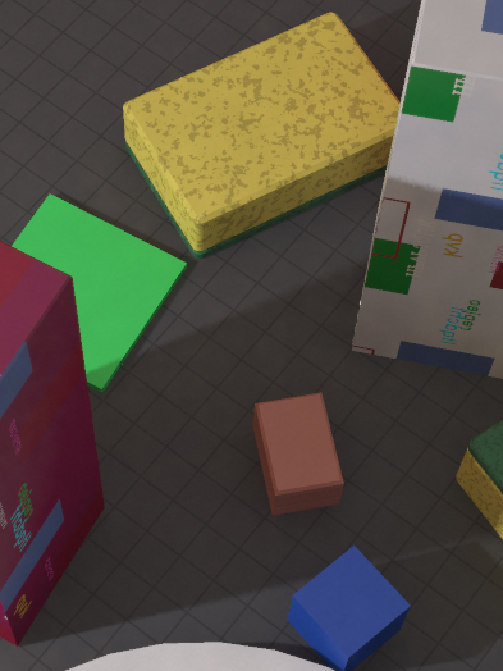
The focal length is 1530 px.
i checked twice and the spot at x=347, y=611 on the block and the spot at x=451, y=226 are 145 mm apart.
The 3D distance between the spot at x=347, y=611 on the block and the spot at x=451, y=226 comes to 145 mm.
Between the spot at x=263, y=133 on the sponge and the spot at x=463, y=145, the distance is 165 mm.
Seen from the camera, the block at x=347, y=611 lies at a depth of 562 mm.
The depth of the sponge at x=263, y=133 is 659 mm.
